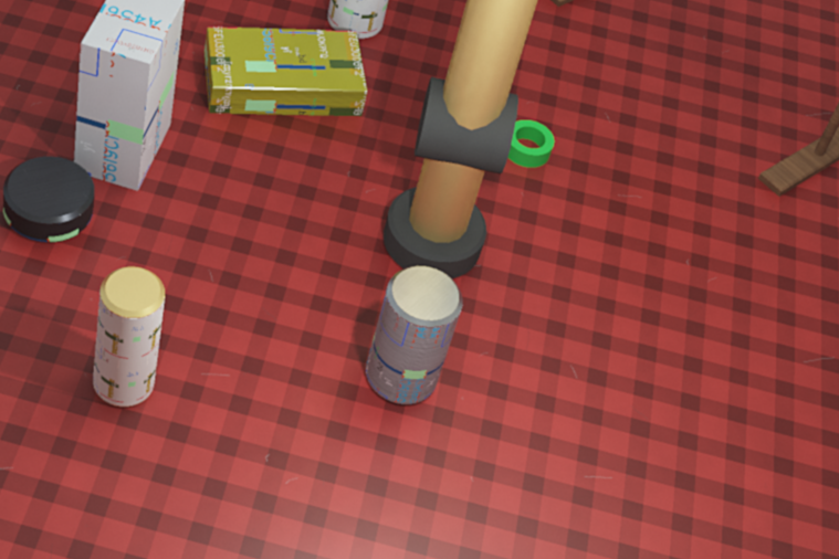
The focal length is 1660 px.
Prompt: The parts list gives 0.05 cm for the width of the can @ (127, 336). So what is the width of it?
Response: About 0.05 metres, going by the photo. Is 0.05 cm a typo?

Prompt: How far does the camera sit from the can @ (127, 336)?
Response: Approximately 1.37 metres.

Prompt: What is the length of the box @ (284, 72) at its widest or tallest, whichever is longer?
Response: Around 0.16 metres long.

